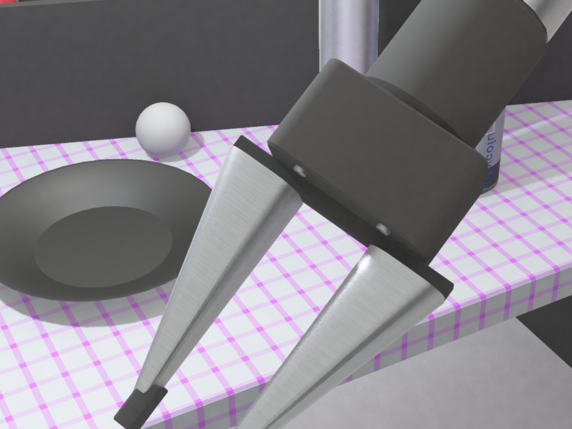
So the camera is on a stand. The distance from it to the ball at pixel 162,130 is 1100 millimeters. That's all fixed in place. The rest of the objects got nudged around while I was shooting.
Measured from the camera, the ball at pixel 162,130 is 1100 millimeters away.
